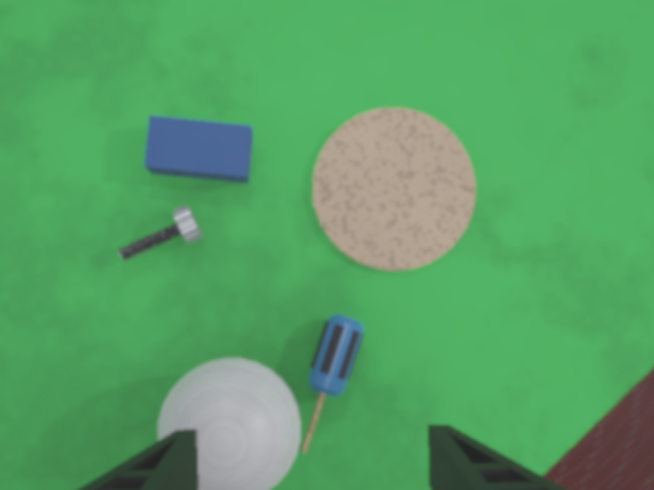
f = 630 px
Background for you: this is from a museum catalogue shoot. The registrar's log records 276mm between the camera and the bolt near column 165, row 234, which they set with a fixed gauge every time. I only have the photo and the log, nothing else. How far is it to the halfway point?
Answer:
138mm.
